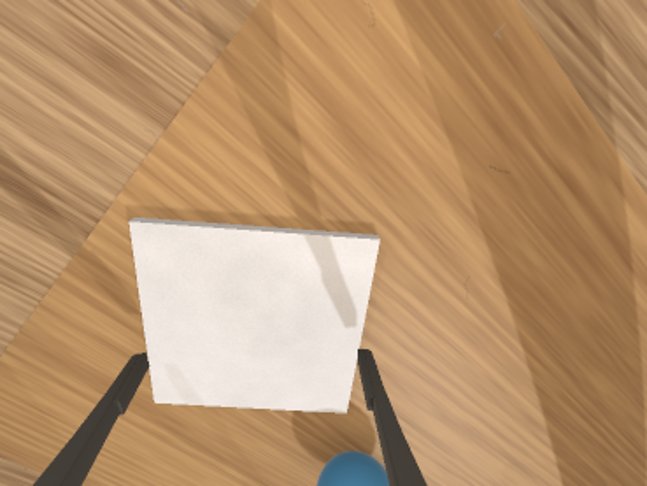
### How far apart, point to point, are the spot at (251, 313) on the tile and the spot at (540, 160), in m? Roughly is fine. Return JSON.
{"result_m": 0.12}

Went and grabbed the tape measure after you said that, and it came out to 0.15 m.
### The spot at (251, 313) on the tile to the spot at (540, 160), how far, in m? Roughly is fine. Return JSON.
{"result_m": 0.15}

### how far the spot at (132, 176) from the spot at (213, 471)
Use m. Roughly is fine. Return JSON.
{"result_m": 0.21}

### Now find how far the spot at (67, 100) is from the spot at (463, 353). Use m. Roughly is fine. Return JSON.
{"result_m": 0.23}

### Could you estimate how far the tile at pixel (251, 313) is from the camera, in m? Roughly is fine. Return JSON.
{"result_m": 0.17}

